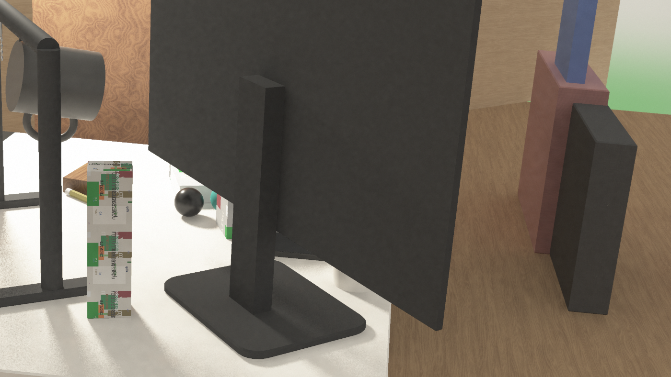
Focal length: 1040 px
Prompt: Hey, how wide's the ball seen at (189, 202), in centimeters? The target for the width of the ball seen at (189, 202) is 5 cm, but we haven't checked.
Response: 4.2 cm

